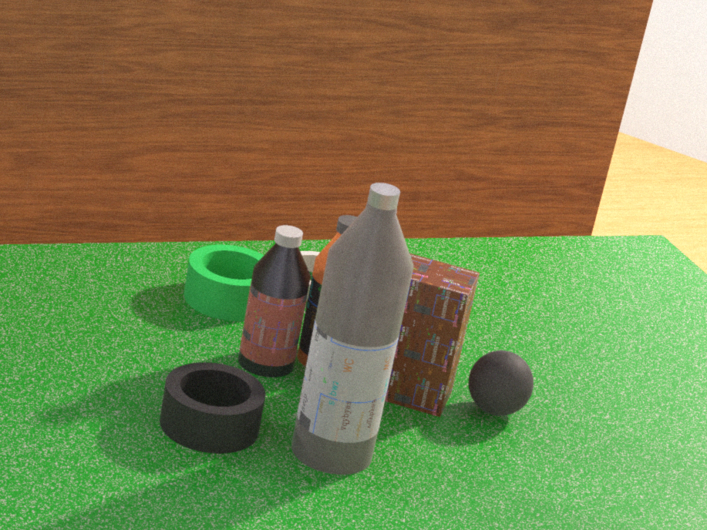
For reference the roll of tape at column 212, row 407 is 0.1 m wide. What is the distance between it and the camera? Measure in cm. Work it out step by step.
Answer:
Real size ≈ 10.0 cm (given)
Opposite edges: (163, 399), (262, 416)
Size in the image = √((262 - 163)² + (416 - 399)²) = 100 px
Focal length ≈ 1790 px
Distance from the camera = focal length × real size / size in the image = 1790 × 10.0 / 100 = 179.0 cm
